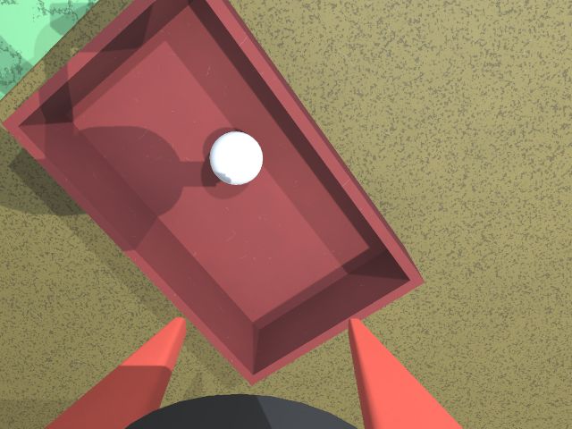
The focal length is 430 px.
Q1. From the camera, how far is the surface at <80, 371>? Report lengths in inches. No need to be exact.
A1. around 17 inches

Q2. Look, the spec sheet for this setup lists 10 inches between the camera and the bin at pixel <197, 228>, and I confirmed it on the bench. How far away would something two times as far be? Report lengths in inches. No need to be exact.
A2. 20 inches

